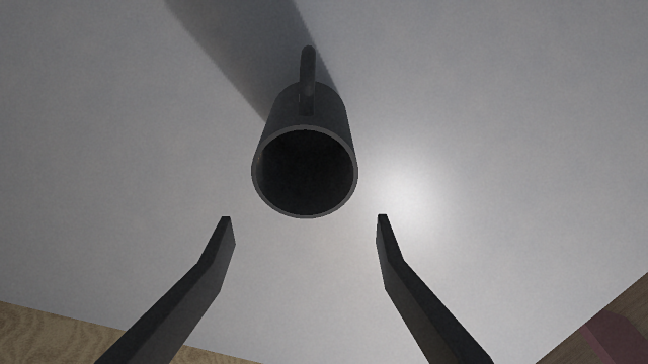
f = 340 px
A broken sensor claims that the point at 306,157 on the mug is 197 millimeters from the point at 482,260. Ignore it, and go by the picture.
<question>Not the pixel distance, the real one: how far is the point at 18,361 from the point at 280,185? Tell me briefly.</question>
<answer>About 388 millimeters.</answer>
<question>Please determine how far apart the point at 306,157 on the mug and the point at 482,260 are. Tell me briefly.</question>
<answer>About 248 millimeters.</answer>
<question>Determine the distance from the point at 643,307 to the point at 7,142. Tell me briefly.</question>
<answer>It's about 1967 millimeters.</answer>
